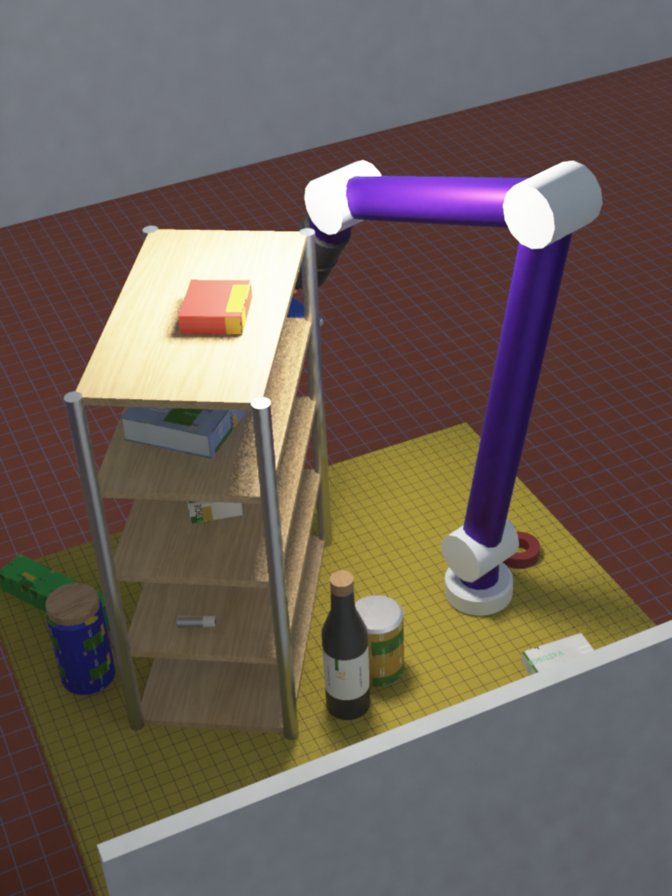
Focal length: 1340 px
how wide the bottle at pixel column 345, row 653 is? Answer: approx. 0.2 ft
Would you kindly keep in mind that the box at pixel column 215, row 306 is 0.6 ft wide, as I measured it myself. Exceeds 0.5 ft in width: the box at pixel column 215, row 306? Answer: yes
